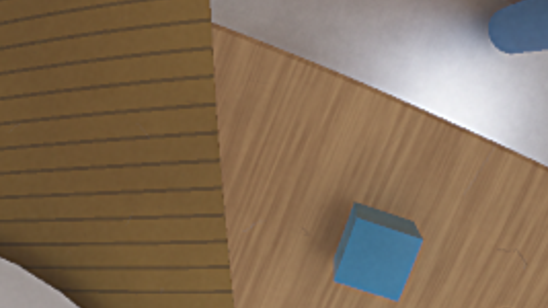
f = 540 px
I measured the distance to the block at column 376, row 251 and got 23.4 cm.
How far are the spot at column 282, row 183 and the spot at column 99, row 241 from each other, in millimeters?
105
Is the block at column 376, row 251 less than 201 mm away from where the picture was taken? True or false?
false
